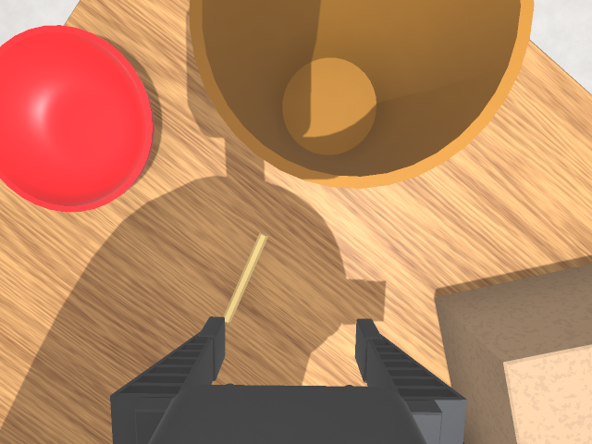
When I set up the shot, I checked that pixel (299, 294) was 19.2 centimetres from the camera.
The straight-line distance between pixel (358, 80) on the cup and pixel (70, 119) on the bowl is 15.7 centimetres.
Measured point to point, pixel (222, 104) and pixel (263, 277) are 12.7 centimetres apart.
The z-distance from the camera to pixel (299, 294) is 19.2 centimetres.
